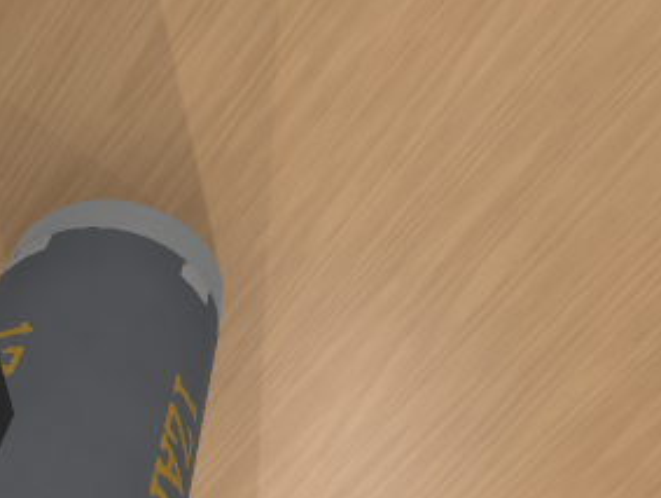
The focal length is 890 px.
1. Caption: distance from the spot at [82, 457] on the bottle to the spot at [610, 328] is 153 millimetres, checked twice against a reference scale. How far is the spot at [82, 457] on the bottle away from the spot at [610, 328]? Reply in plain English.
No need to estimate: it's 153 millimetres.
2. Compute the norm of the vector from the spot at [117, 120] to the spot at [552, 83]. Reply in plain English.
Straight line: 107 millimetres.
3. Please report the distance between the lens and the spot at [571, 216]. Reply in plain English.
Depth: 234 millimetres.
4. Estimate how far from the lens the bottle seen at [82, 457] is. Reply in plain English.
The depth is 164 millimetres.
